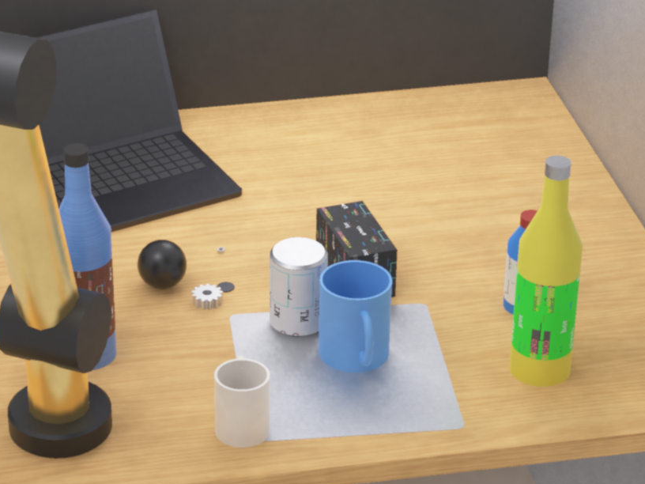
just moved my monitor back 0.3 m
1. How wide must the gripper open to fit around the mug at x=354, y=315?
roughly 0.09 m
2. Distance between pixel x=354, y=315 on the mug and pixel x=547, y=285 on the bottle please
roughly 0.24 m
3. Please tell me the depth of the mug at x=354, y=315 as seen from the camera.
roughly 2.55 m
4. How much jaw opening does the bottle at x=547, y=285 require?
roughly 0.08 m
